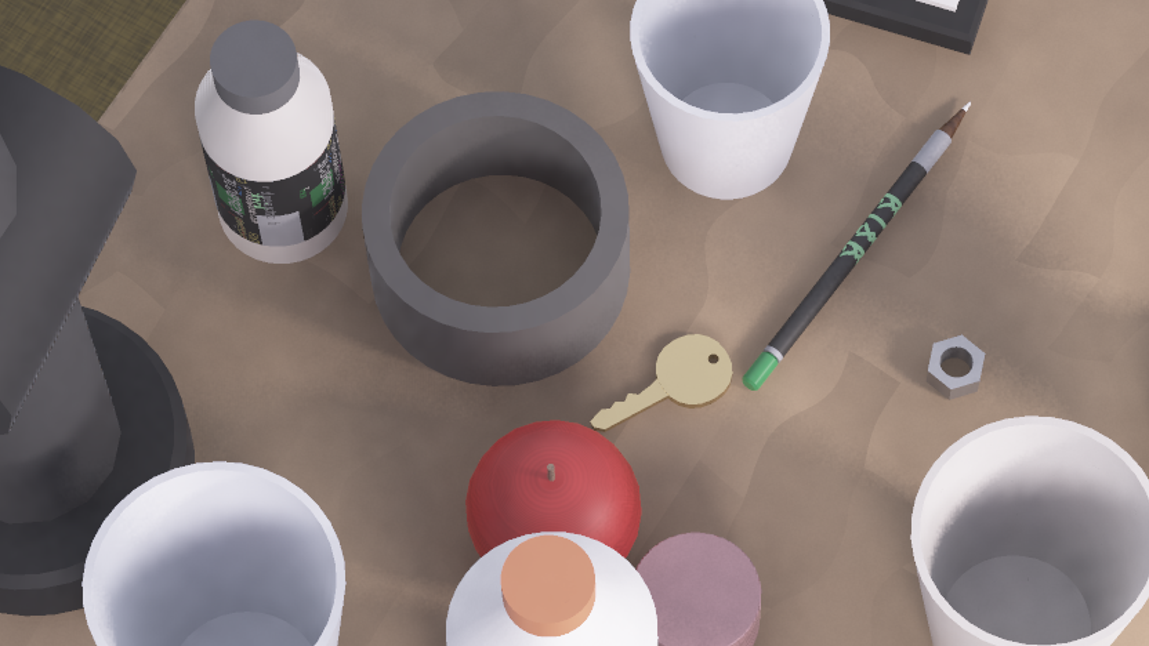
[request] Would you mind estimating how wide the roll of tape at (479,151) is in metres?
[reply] 0.09 m
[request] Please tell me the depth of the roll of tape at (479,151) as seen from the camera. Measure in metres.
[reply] 1.46 m
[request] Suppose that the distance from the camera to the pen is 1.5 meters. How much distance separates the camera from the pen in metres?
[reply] 1.5 m
